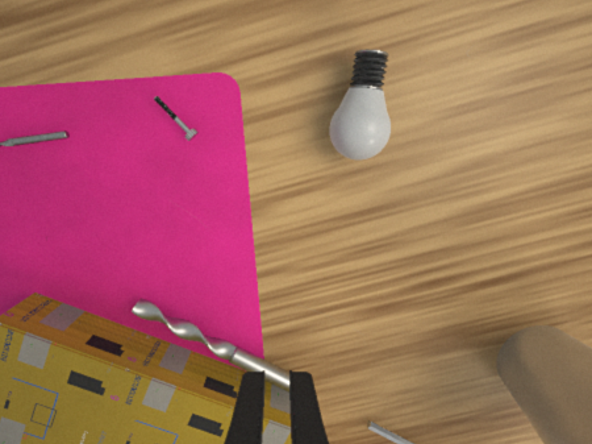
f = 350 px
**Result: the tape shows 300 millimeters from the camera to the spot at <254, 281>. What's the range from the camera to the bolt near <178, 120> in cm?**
Approximately 25.7 cm

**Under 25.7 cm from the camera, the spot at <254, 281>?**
No

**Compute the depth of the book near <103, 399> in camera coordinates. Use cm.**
Approximately 27.2 cm

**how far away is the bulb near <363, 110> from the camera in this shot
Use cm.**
Approximately 23 cm

